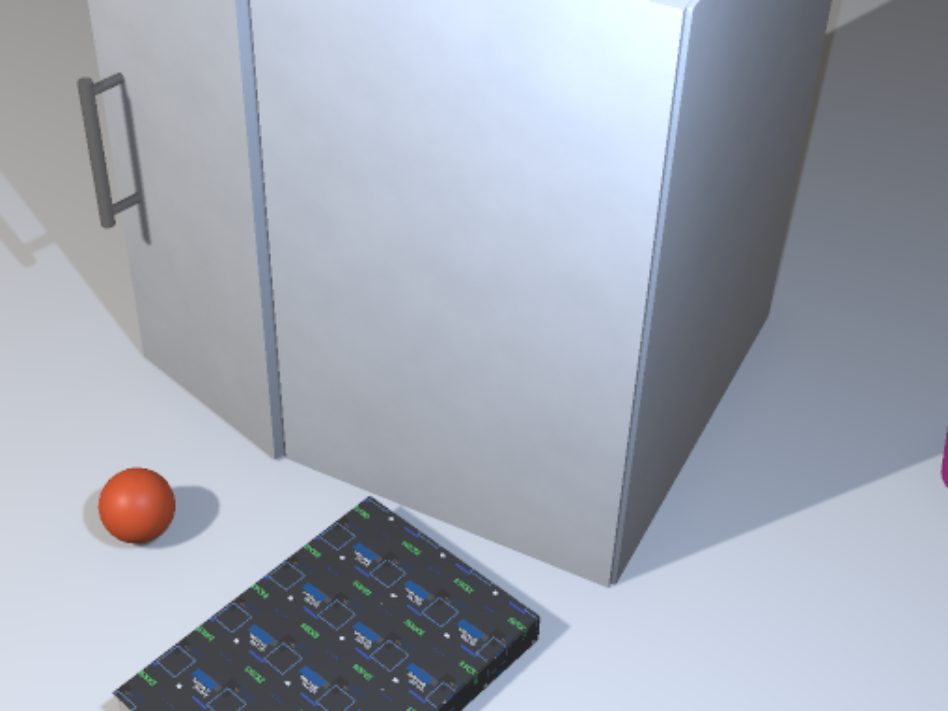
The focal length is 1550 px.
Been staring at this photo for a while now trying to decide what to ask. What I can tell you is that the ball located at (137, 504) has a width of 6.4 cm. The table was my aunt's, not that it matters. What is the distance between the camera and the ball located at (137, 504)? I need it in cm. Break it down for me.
True span = 6.4 cm (from the question)
Edge pixels: (99, 505), (174, 505)
Span in the image = 174 - 99 = 75 px
Depth = focal length × true span / span in the image = 1550 × 6.4 / 75 = 132.3 cm
